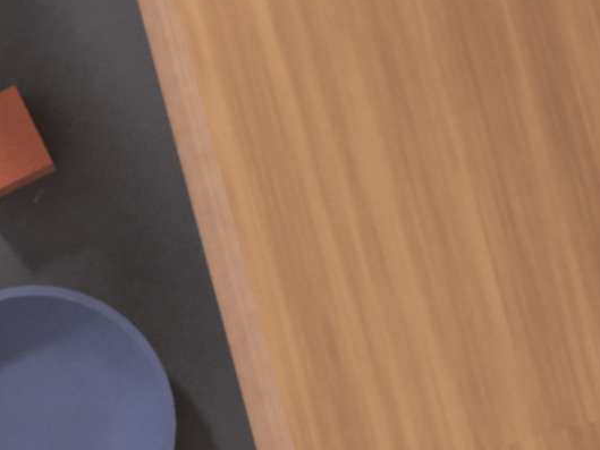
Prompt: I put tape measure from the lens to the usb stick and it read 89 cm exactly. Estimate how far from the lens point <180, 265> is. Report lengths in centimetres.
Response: 132.9 cm

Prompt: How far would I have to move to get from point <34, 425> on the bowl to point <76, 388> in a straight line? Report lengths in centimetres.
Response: 1.7 cm

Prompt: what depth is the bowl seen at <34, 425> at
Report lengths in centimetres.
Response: 132.1 cm

